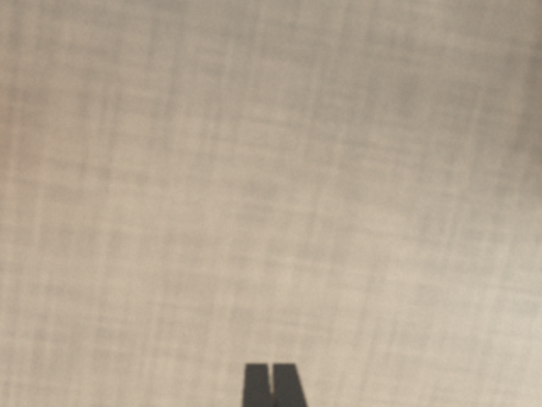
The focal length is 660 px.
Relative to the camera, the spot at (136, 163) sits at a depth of 8 inches.
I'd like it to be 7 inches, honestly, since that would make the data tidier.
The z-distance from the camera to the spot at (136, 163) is 8 inches.
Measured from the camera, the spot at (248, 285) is 9 inches away.
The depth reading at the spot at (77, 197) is 8 inches.
